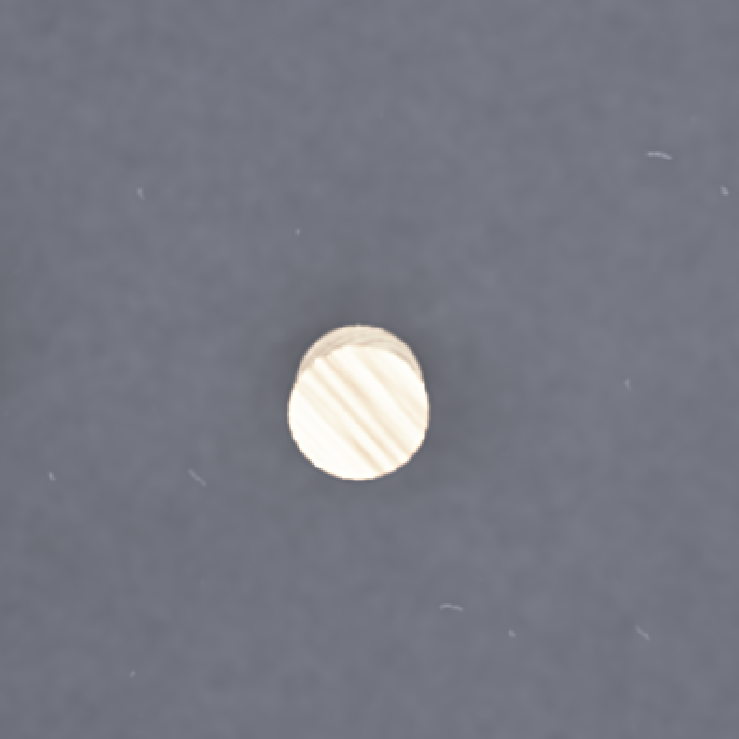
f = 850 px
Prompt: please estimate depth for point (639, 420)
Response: 0.268 meters.

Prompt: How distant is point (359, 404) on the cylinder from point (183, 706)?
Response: 0.134 meters.

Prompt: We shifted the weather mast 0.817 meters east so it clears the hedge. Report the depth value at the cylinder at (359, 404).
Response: 0.237 meters.

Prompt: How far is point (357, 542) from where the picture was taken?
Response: 0.278 meters.

